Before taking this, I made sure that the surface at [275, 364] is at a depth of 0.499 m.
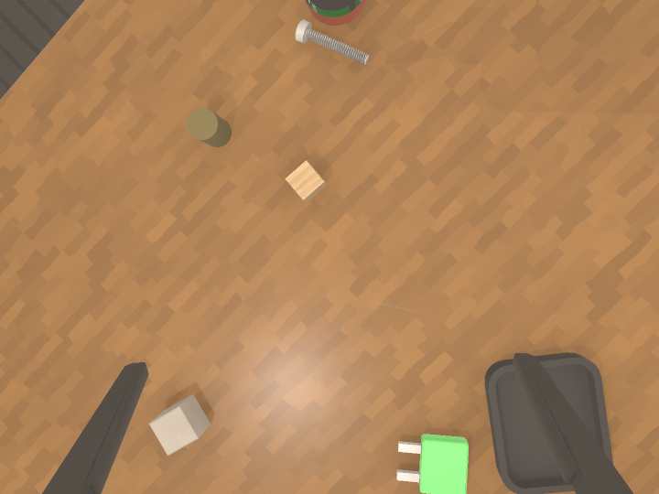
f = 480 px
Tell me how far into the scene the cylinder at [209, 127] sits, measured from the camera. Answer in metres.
0.452 m
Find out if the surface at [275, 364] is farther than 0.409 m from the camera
yes
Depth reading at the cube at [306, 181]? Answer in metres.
0.459 m
